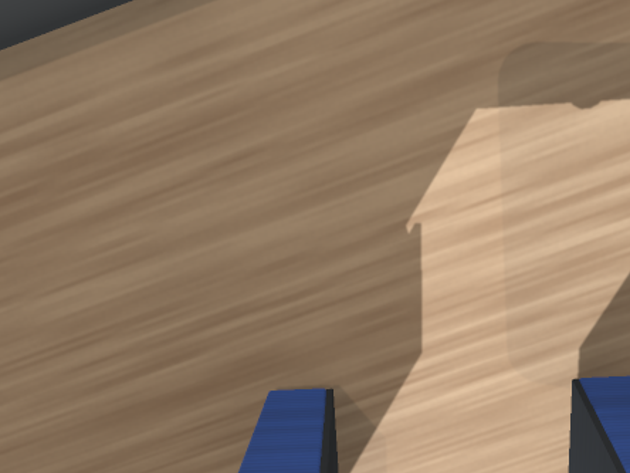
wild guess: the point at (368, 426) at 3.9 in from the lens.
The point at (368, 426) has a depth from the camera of 4.5 in.
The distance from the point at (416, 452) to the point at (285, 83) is 2.3 in.
